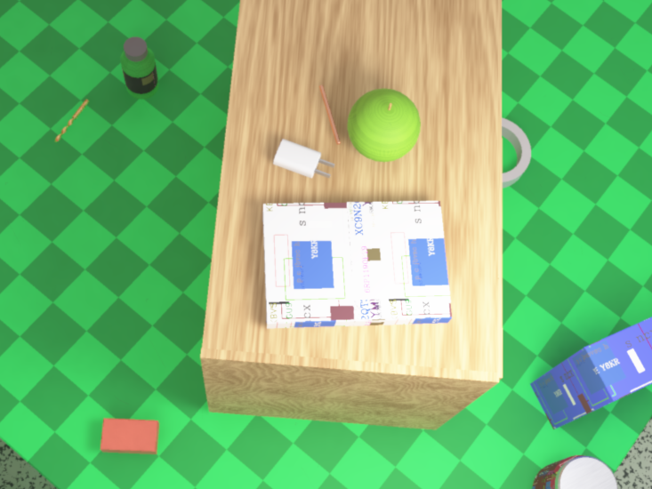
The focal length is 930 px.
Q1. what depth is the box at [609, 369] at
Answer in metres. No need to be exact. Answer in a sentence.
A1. I'd say 1.02m.

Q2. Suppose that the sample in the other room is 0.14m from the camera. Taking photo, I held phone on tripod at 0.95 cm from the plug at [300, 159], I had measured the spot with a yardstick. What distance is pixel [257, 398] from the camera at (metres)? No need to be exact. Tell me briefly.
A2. Approximately 1.06m.

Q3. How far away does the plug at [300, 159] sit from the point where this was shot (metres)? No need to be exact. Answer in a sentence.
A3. I think there's been a mix-up: it looks like 0.95m, not 0.95 cm.

